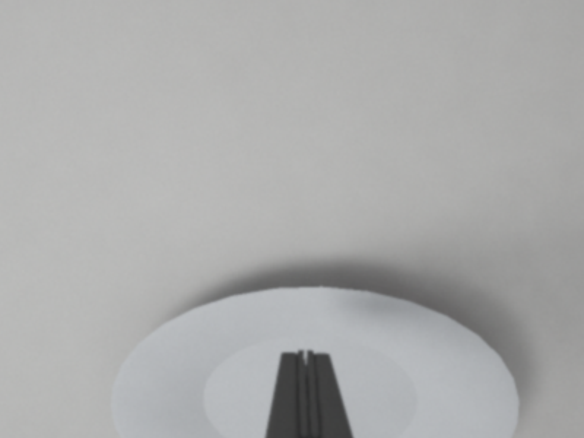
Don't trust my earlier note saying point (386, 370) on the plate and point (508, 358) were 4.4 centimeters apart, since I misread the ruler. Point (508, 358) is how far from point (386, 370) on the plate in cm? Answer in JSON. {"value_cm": 5.3}
